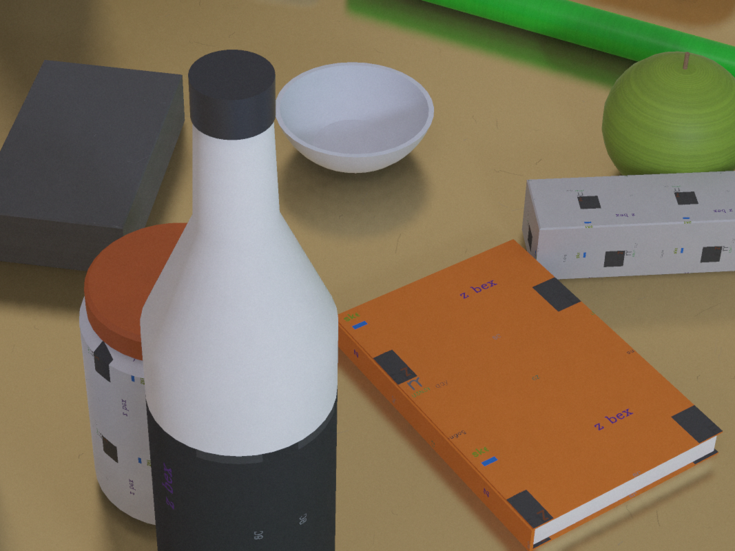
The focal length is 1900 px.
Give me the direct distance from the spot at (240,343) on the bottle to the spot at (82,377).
As the crow flies, the spot at (240,343) on the bottle to the spot at (82,377) is 0.291 metres.
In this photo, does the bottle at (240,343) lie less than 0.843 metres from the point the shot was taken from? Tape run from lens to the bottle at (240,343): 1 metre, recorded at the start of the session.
No.
